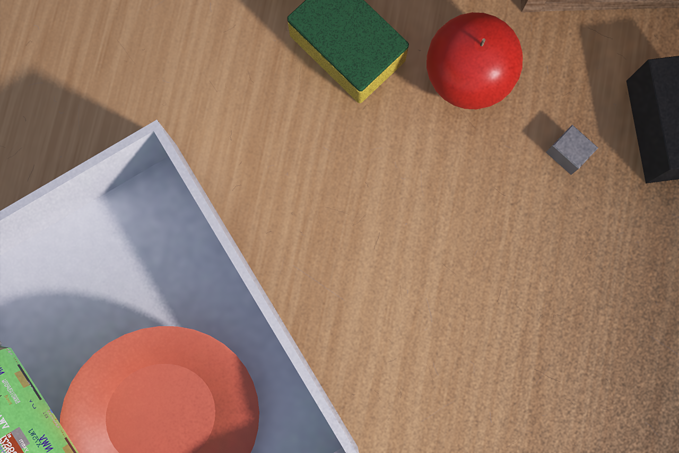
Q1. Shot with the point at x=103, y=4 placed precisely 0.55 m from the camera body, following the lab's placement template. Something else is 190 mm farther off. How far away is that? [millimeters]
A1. 740 mm

